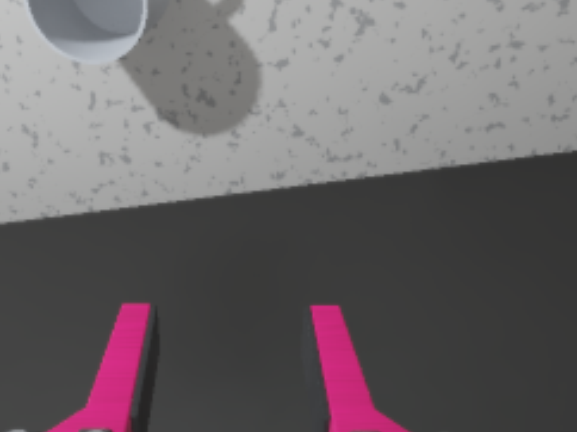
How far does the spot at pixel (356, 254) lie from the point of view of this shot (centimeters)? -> Looks like 42.9 cm.
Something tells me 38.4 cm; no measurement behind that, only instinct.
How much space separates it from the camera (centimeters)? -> It's about 42.9 cm away.
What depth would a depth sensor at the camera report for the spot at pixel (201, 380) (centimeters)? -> 34.2 cm, roughly.
